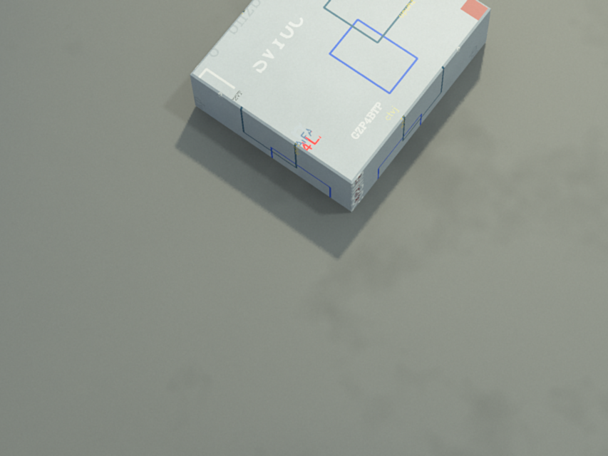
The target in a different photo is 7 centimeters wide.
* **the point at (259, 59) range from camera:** 70 centimeters
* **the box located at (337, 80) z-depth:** 69 centimeters
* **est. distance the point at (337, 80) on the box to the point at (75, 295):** 12 centimeters
